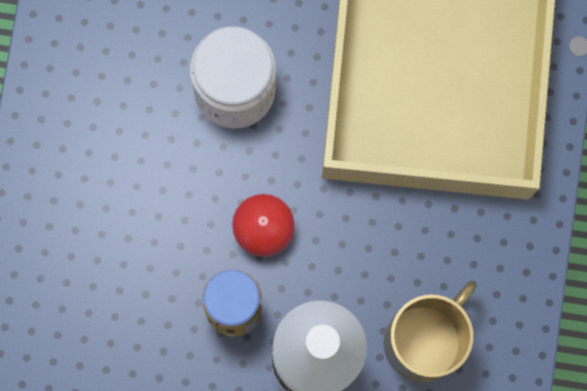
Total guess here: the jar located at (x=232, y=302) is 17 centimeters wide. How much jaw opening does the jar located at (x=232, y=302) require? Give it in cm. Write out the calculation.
Depth ~ 175.8 cm
Edge pixels: (202, 302), (261, 302)
Span in pixels = 261 - 202 = 59 px
Focal length ~ 1760 px
Real span = depth * span in pixels / focal length = 175.8 * 59 / 1760 = 5.9 cm
